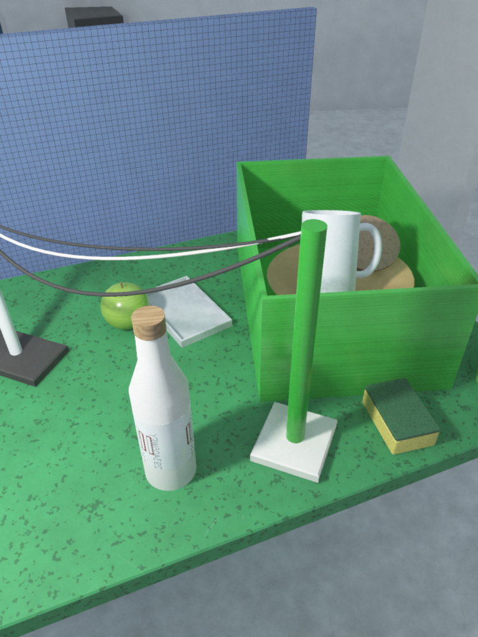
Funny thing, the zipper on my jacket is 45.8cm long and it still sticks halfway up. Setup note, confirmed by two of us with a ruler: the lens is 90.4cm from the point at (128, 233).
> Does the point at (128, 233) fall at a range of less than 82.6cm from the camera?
No
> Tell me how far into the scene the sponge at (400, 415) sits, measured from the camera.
Approximately 48.9cm
